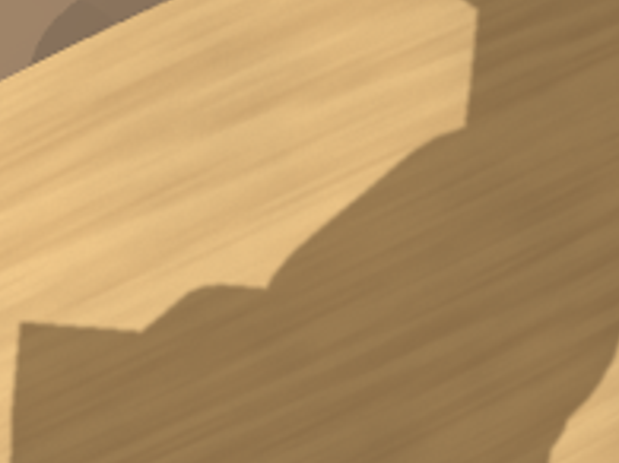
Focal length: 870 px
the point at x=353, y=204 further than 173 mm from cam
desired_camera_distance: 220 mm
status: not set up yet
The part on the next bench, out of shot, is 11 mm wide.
yes
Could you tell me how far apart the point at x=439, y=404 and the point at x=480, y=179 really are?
58 mm
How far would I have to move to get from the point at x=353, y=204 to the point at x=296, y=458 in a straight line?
64 mm
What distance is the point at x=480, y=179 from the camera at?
219 mm
